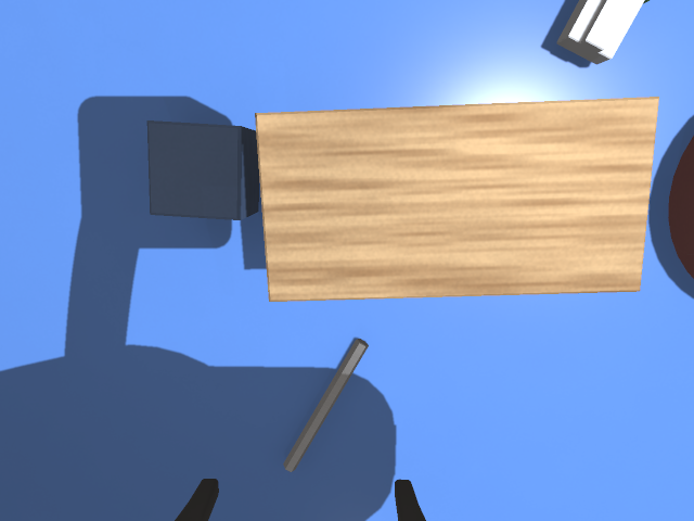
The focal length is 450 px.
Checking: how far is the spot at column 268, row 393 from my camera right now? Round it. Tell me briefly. The depth of the spot at column 268, row 393 is 5 inches.
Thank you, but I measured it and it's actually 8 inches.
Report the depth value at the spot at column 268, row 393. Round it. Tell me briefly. The distance from the camera to the spot at column 268, row 393 is 8 inches.
